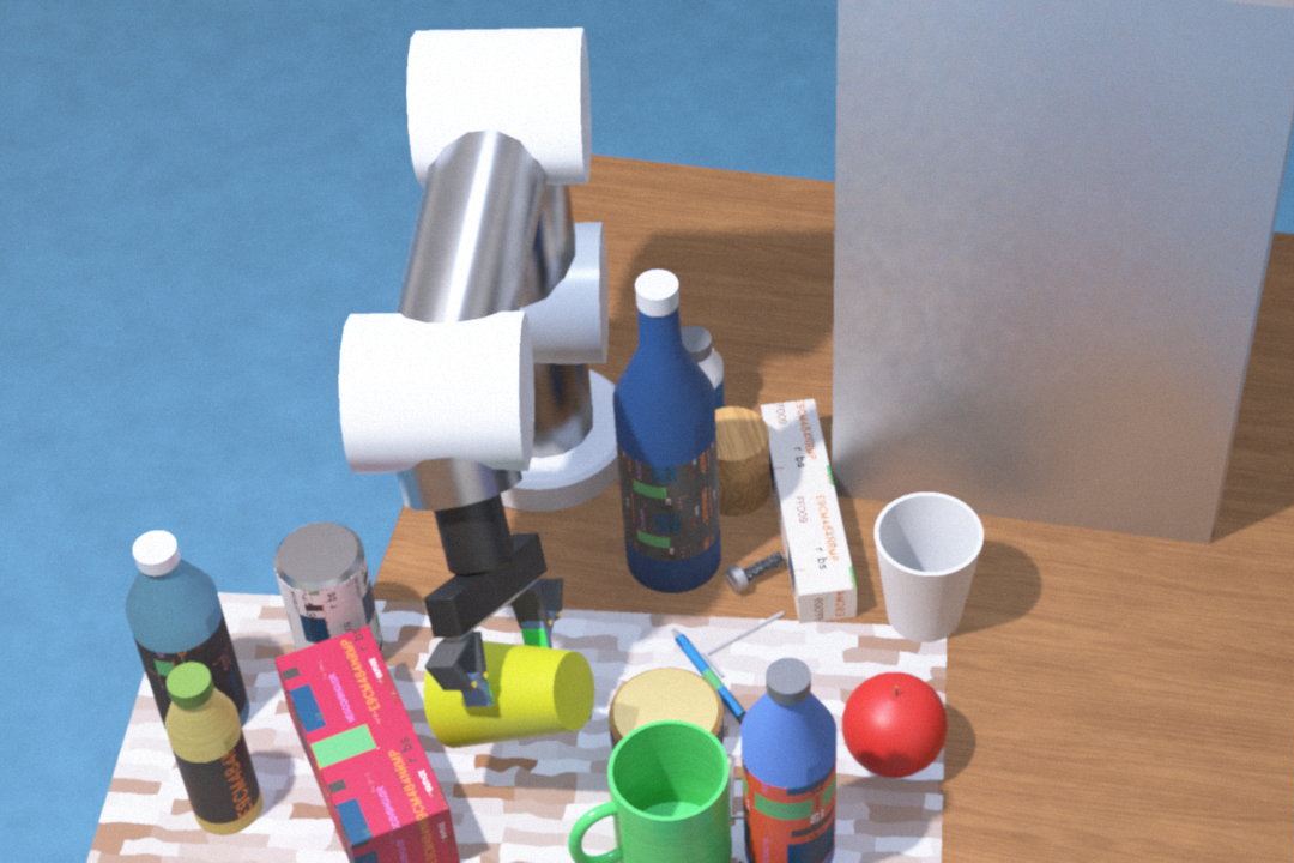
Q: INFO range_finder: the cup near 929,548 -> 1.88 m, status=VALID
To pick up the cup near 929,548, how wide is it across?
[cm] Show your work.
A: Depth = 188.0 cm (from the question)
Endpoints: (880, 567), (974, 567)
Size in pixels = 974 - 880 = 94 px
Focal length ~ 2400 px
Physical size = depth * size in pixels / focal length = 188.0 * 94 / 2400 = 7.4 cm
